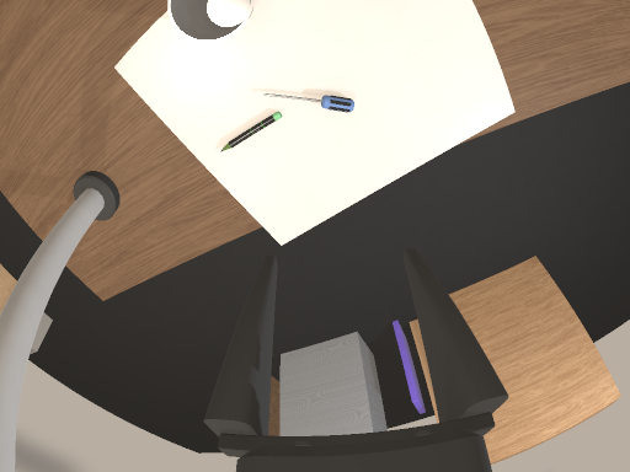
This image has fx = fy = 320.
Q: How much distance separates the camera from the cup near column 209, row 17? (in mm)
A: 312 mm
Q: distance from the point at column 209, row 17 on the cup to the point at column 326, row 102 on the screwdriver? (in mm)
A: 189 mm
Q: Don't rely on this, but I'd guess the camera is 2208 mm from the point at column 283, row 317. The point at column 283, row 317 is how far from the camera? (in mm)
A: 2080 mm
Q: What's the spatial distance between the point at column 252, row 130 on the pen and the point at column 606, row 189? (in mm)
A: 2430 mm
